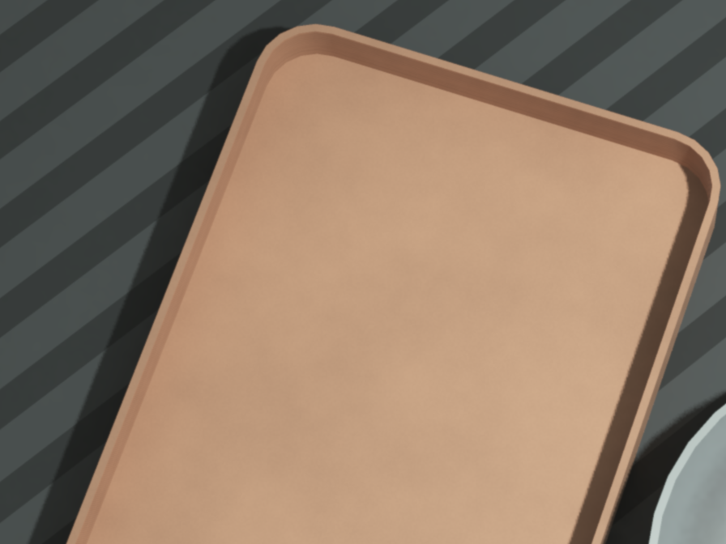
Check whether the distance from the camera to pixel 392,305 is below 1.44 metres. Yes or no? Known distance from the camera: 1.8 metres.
no
